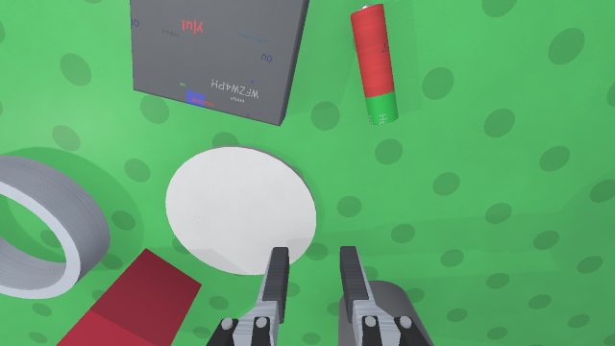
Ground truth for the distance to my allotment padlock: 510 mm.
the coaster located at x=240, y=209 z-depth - 155 mm
